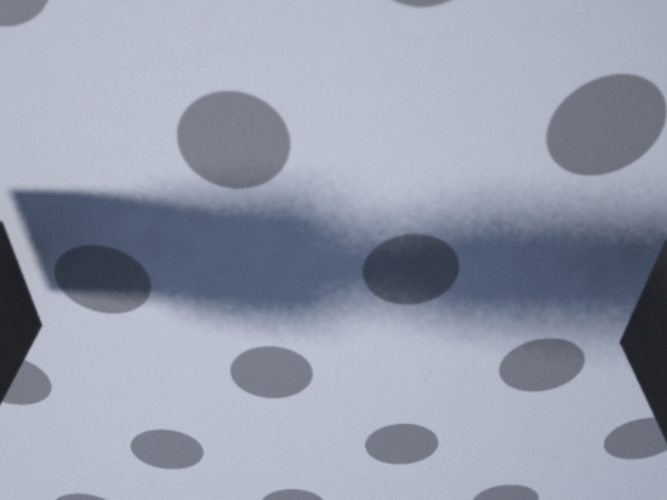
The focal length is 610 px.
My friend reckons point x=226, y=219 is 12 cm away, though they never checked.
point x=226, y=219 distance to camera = 10 cm
